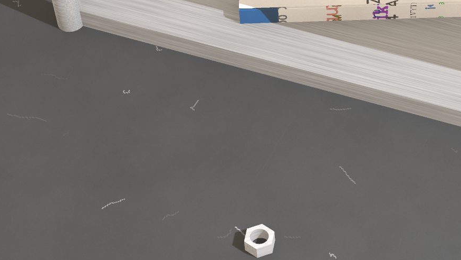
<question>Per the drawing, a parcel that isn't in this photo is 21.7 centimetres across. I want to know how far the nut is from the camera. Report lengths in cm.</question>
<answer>74.5 centimetres</answer>
